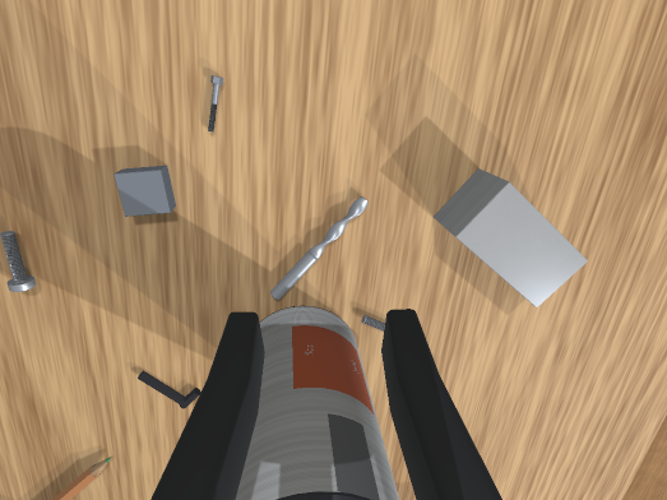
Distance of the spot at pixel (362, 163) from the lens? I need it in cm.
Depth: 21 cm.

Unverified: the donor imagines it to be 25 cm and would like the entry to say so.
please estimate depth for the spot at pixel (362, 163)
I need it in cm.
Its depth is about 21 cm.

